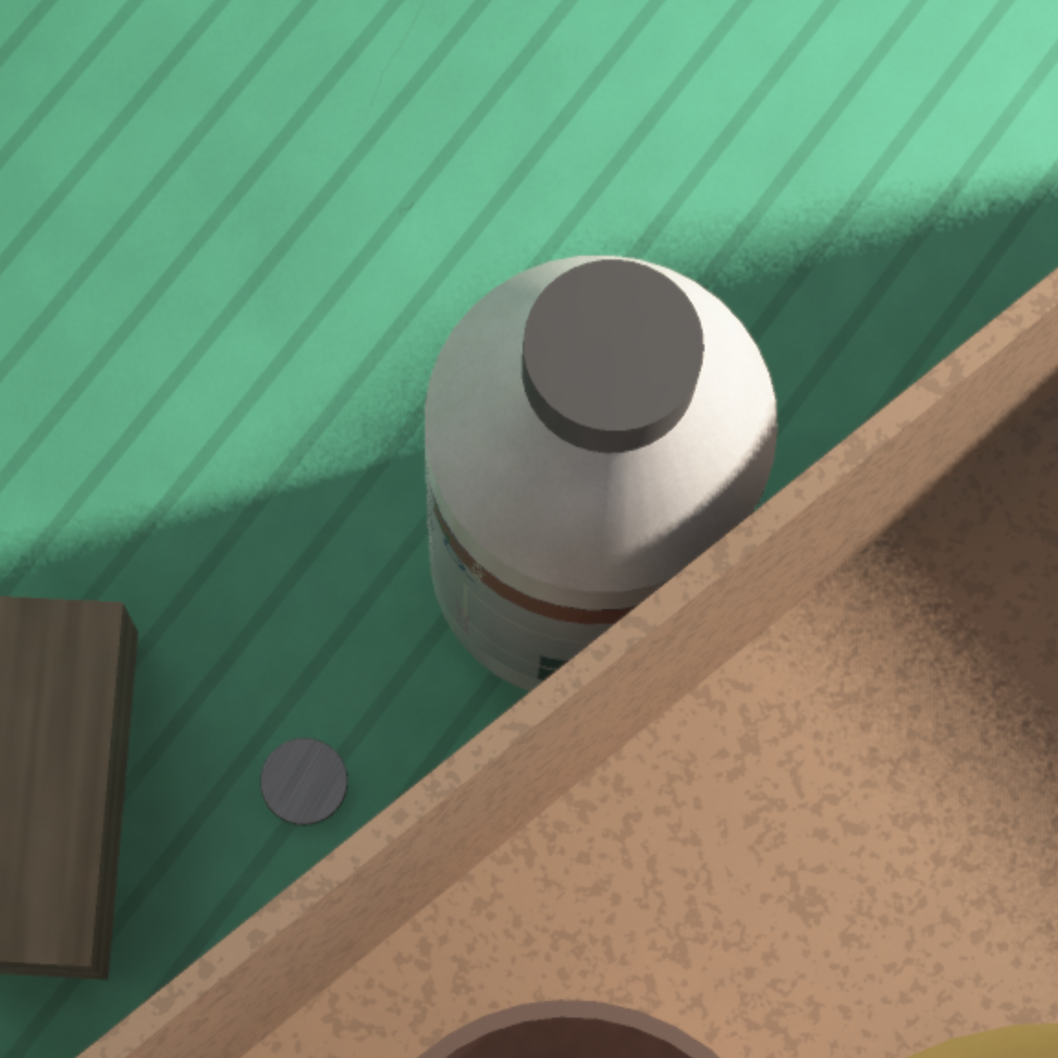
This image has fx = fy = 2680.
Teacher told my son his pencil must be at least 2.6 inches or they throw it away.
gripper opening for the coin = 0.7 inches
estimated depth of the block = 21.2 inches
